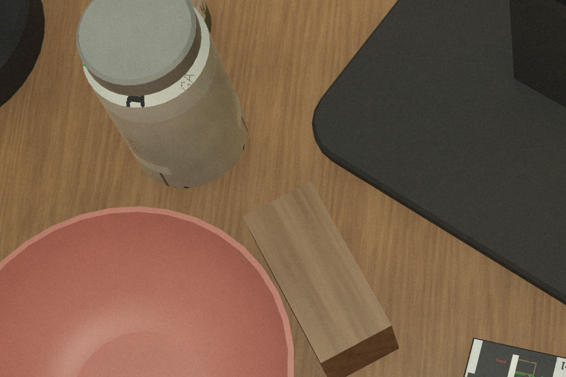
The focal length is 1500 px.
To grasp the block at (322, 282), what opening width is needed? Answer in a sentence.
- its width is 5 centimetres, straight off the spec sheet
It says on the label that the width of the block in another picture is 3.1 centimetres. The span of the block at (322, 282) from edge to edge is 5 centimetres.
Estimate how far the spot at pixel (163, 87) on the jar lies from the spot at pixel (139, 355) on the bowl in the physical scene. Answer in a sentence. A string stretched from the spot at pixel (139, 355) on the bowl to the spot at pixel (163, 87) on the jar would measure 19 centimetres.
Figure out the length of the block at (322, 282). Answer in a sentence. The true length of the block at (322, 282), not its pixel size, is 12.3 centimetres.
